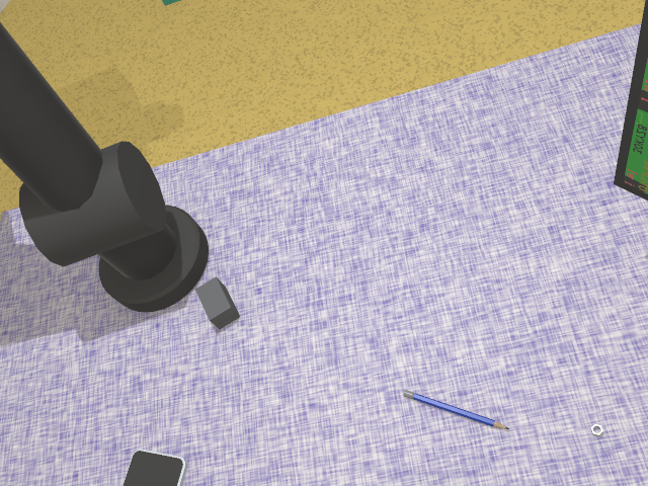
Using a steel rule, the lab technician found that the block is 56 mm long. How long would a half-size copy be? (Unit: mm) 28
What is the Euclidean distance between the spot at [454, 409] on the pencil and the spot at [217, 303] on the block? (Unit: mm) 301
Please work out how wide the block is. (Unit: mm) 34
